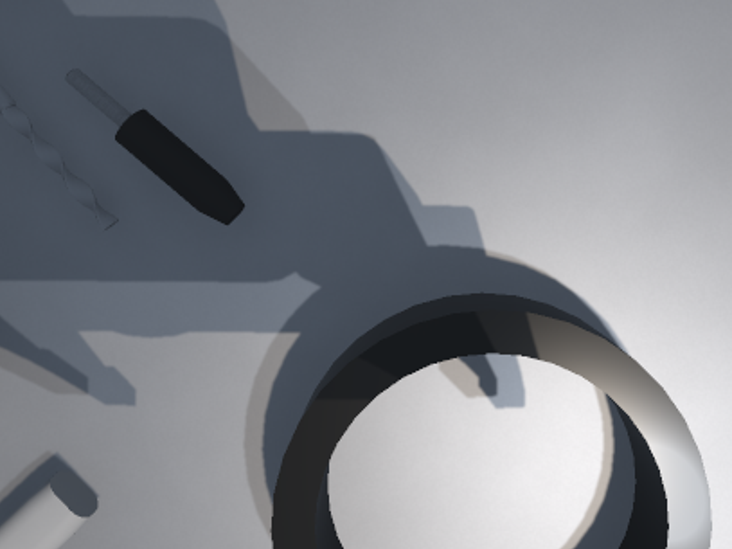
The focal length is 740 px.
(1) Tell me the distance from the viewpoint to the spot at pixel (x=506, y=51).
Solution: Depth: 172 millimetres.
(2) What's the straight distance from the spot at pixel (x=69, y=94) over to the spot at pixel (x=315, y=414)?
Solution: It's about 96 millimetres.
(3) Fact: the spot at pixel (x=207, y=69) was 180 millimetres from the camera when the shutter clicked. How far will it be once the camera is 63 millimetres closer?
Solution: That comes to 117 millimetres.
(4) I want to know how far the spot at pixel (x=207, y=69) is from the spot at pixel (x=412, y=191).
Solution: I get 58 millimetres.
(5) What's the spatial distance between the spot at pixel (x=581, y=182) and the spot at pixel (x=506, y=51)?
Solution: Straight line: 37 millimetres.
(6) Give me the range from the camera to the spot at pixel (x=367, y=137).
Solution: The depth is 180 millimetres.
